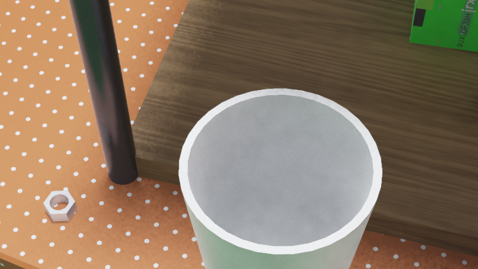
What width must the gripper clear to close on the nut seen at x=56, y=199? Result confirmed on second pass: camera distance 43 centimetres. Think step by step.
Depth ≈ 43.0 cm (given)
Edge pixels: (48, 213), (72, 198)
Size in the image = √((72 - 48)² + (213 - 198)²) = 28 px
Focal length ≈ 920 px
True size = depth × size in the image / focal length = 43.0 × 28 / 920 = 1.3 cm
